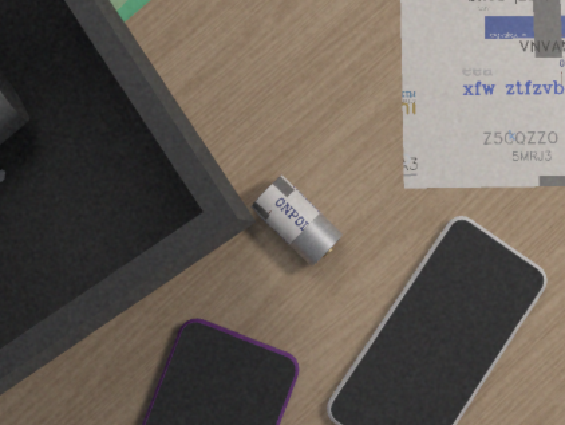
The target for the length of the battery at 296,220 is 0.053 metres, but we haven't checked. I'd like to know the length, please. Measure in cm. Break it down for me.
Distance from the camera ≈ 70.3 cm
Endpoints: (265, 190), (329, 252)
Size in the image = √((329 − 265)² + (252 − 190)²) = 89 px
Focal length ≈ 1230 px
Actual size = distance from the camera × size in the image / focal length = 70.3 × 89 / 1230 = 5.1 cm
